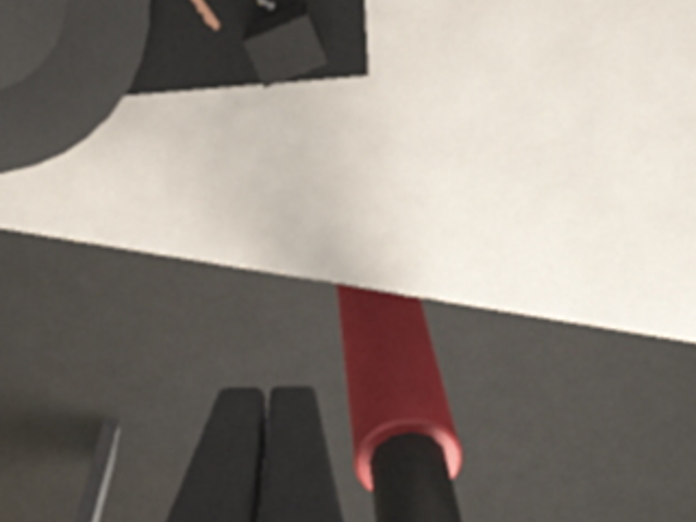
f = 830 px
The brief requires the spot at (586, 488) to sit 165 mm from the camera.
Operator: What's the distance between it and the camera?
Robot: Roughly 2003 mm from the viewpoint.
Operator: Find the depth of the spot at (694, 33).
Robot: Maybe 563 mm.
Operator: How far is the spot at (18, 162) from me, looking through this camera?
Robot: Close to 561 mm.
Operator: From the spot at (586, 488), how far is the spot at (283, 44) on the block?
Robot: It's about 1738 mm.
